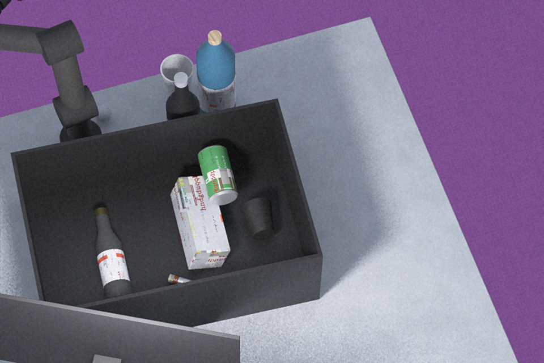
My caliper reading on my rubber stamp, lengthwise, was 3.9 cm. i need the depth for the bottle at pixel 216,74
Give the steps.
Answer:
Actual size: about 8.5 cm
Edges: (197, 72), (235, 71)
Size in pixels = sqrt((235 - 197)^2 + (72 - 71)^2) = 38 px
Focal length: about 1720 px
Depth = focal length * actual size / size in pixels = 1720 * 8.5 / 38 = 384.7 cm
